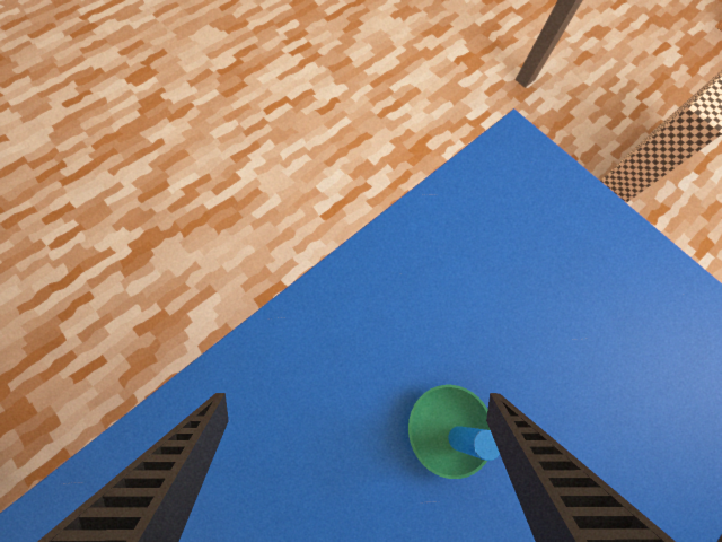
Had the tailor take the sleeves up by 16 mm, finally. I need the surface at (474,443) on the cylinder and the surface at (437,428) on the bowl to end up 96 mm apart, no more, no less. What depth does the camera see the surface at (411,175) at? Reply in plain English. The camera sees the surface at (411,175) at a depth of 1597 mm.
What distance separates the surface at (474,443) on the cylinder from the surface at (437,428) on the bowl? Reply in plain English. Straight-line distance, the surface at (474,443) on the cylinder to the surface at (437,428) on the bowl: 89 mm.
